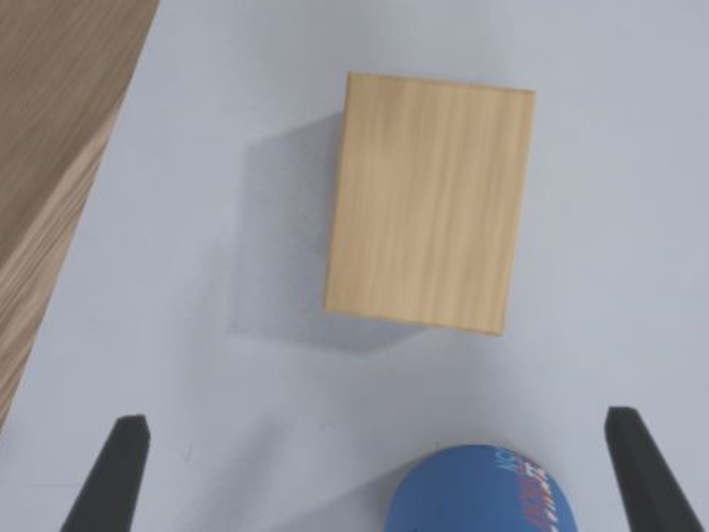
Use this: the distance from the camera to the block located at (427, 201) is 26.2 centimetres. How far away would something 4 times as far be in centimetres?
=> 104.8 cm.
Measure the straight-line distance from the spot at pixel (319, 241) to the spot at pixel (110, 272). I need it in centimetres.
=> 10.9 cm.
